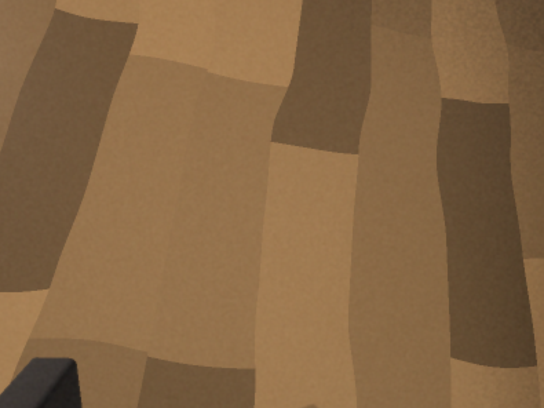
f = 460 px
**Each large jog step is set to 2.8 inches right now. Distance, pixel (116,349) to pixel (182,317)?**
Straight line: 1.3 inches.

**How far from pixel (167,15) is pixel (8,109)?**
They're about 4.3 inches apart.

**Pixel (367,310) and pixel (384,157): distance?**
Looks like 3.7 inches.

